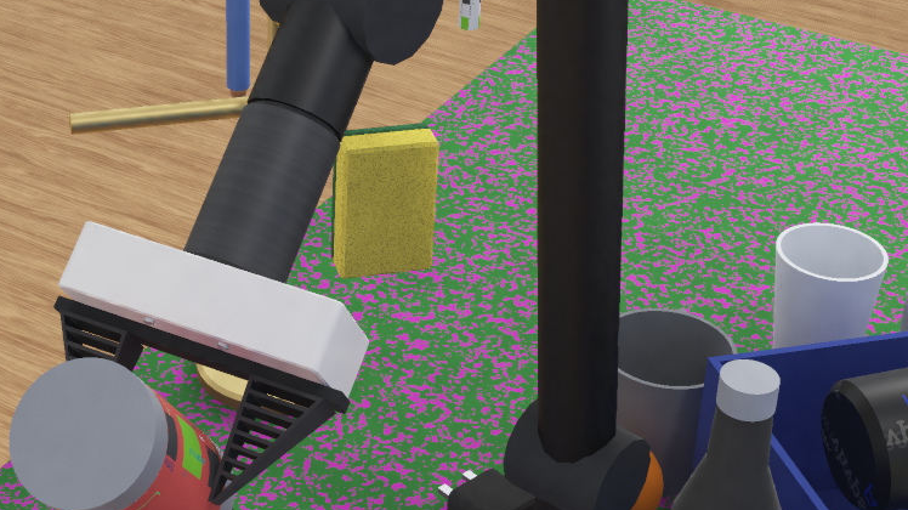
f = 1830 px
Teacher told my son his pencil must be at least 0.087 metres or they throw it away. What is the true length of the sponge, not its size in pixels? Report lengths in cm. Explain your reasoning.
Distance ≈ 105.5 cm
Endpoints: (382, 273), (387, 127)
Size in pixels = sqrt((387 - 382)^2 + (273 - 127)^2) = 146 px
Actual size = distance * size in pixels / focal length = 105.5 * 146 / 1830 = 8.4 cm
